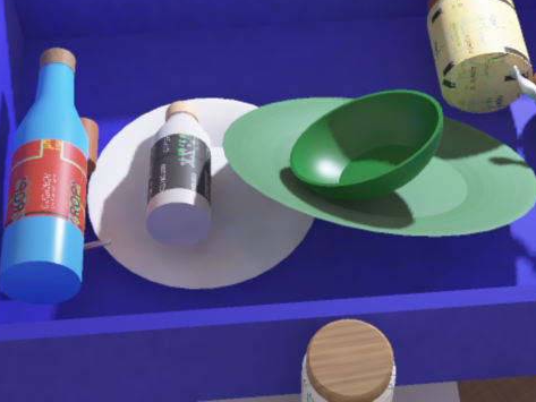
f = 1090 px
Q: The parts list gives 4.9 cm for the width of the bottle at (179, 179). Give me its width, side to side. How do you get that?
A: True size ~ 4.9 cm (as stated)
There's nothing to calculate: the width is 4.9 cm.
